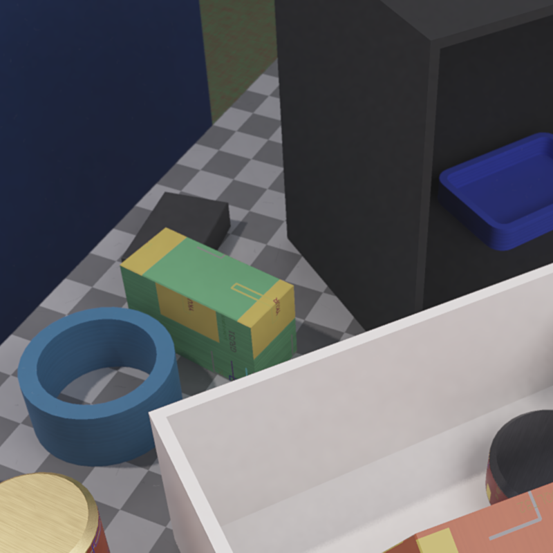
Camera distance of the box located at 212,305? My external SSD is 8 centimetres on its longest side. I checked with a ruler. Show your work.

True size ≈ 13.4 cm
Endpoints: (120, 268), (296, 348)
Apparent size = √((296 − 120)² + (348 − 268)²) = 193 px
Focal length ≈ 1020 px
Depth = focal length × true size ÷ apparent size = 1020 × 13.4 ÷ 193 = 70.8 cm
